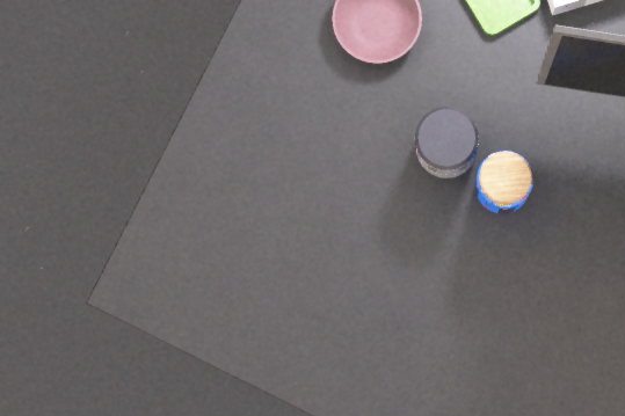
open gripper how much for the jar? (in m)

0.06 m.

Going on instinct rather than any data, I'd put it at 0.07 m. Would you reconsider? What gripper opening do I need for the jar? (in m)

0.06 m.

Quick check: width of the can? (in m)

0.07 m.

